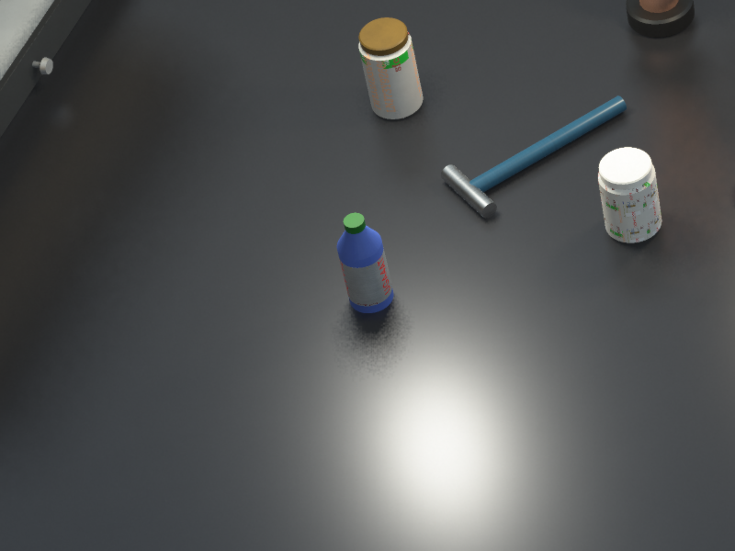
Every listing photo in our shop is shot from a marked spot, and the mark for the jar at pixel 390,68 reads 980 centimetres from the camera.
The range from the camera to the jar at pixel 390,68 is 980 centimetres.
